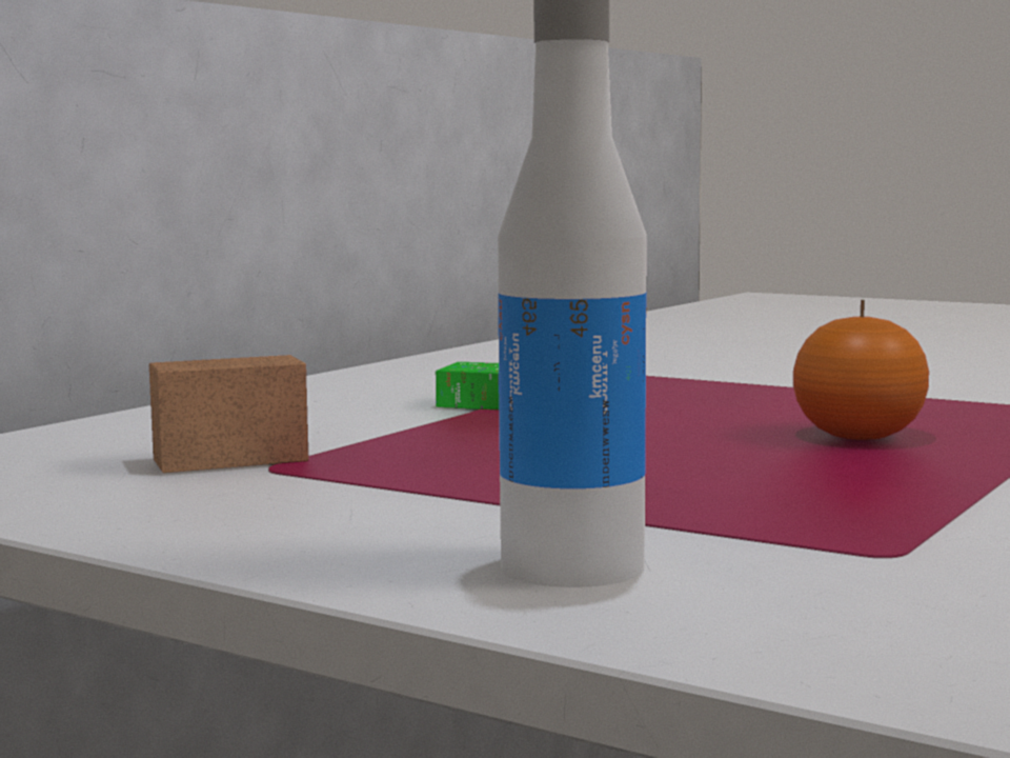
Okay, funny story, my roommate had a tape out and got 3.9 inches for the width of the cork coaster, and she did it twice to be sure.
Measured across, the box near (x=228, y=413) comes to 2.4 inches.
